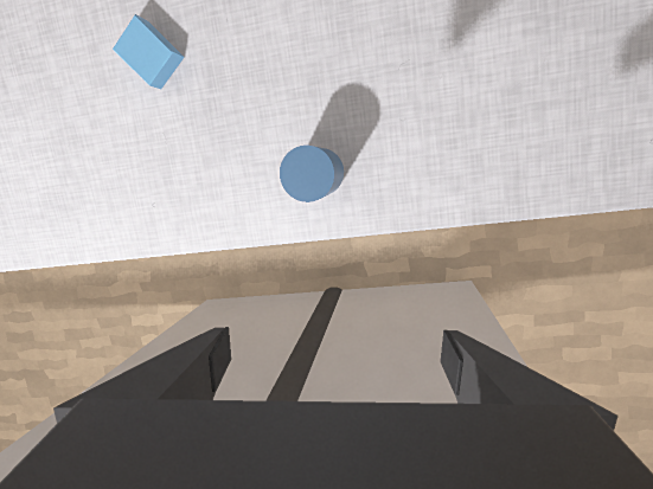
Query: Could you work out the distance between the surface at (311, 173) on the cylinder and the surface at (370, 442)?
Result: 19.2 centimetres
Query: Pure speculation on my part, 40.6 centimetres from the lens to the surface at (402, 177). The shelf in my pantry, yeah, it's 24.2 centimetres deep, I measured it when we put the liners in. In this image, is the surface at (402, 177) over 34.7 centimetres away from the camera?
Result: nope
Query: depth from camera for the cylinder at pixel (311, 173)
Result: 23.9 centimetres
